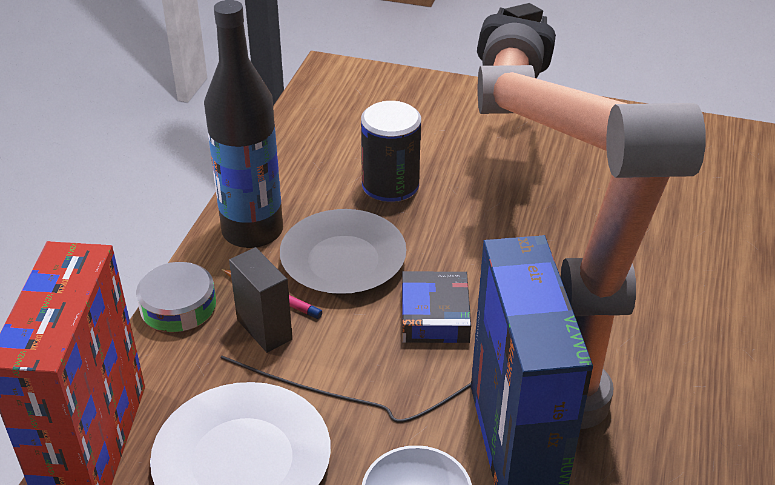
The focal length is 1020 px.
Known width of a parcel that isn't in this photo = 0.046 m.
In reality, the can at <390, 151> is 0.072 m wide.
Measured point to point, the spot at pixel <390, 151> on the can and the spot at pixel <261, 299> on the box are 0.287 m apart.
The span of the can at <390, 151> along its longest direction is 0.126 m.
